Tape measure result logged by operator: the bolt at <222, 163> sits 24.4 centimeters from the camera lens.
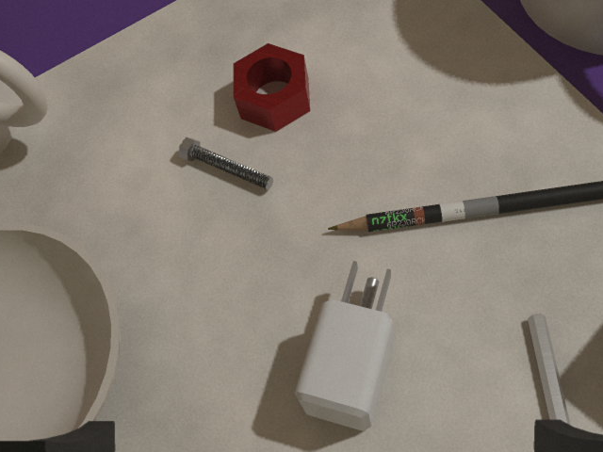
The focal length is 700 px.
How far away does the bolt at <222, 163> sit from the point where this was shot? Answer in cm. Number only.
24.4
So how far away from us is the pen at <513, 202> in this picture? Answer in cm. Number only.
22.4
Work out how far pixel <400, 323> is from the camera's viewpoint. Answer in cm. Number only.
21.6
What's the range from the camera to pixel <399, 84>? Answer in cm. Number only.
25.7
